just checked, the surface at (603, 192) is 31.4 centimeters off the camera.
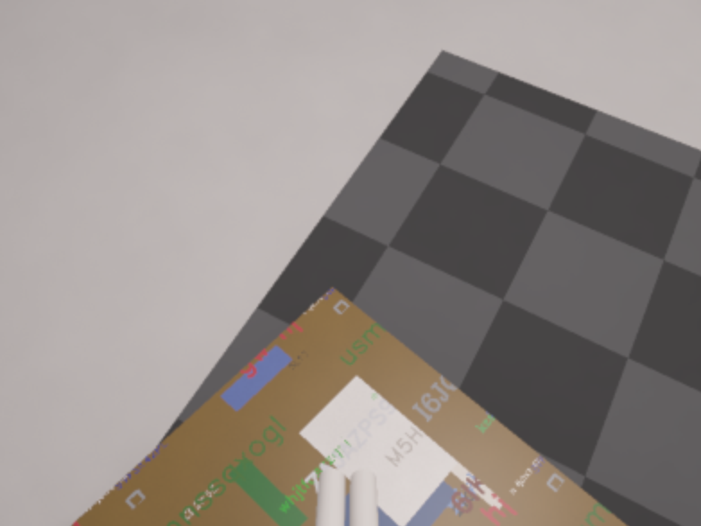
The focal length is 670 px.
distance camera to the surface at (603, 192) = 31.4 centimeters.
